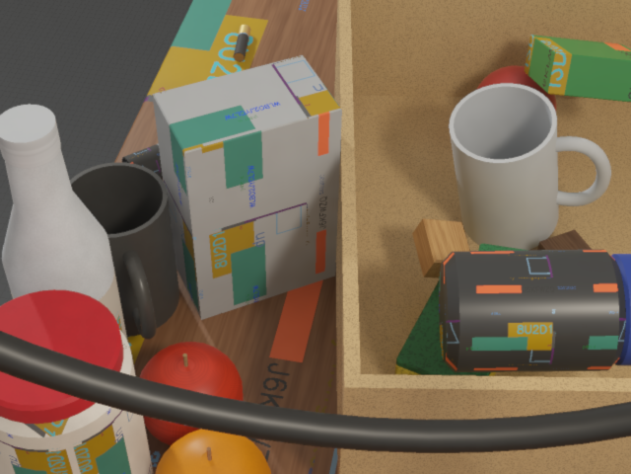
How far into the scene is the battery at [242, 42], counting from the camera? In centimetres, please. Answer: Measured from the camera, the battery at [242, 42] is 95 cm away.
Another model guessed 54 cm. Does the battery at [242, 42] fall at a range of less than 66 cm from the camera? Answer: no
